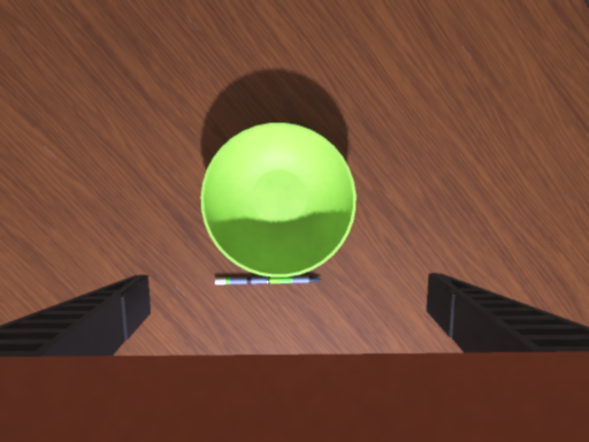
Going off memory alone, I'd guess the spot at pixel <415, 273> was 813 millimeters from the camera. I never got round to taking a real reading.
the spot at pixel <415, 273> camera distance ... 511 millimeters.
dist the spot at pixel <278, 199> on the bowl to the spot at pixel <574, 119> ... 393 millimeters.
